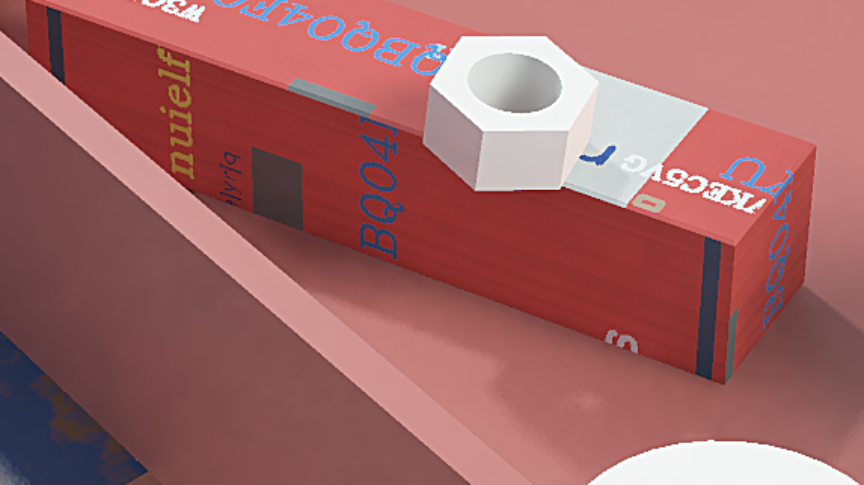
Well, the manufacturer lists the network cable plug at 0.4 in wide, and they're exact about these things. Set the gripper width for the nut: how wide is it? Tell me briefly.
Looks like 1.4 in.
